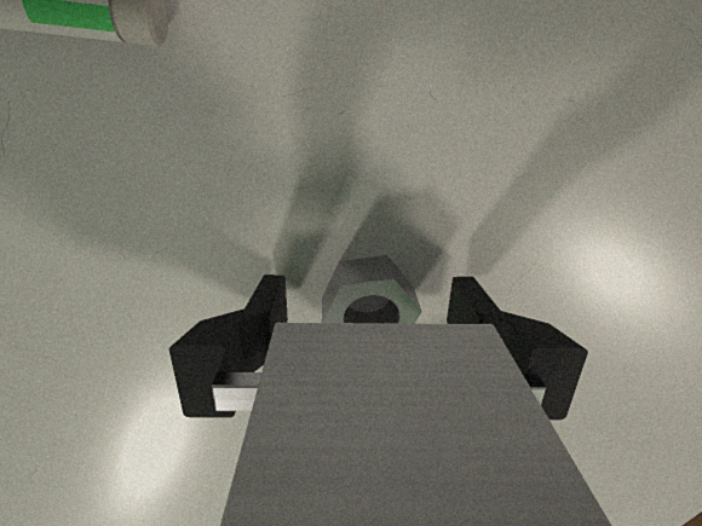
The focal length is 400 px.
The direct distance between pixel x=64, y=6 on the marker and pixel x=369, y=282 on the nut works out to 11.1 cm.
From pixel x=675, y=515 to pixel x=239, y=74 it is 36.5 cm.
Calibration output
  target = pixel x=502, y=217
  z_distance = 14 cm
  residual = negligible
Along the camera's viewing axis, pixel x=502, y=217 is 14 cm out.
